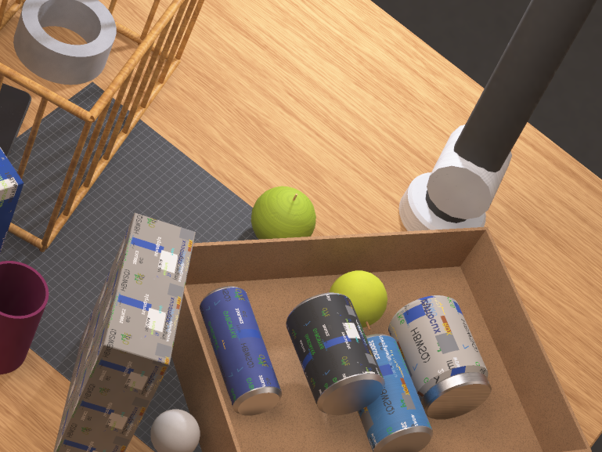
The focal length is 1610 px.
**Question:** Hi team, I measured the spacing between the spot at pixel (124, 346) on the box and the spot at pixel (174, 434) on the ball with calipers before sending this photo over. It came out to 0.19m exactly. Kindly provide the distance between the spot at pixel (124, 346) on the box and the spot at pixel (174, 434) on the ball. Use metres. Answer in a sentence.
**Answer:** Taking depth into account, the spot at pixel (124, 346) on the box and the spot at pixel (174, 434) on the ball are 0.19 m apart.

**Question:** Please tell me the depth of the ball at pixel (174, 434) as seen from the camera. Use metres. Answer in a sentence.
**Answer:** In camera coordinates, the ball at pixel (174, 434) has a depth of 1.55 m.

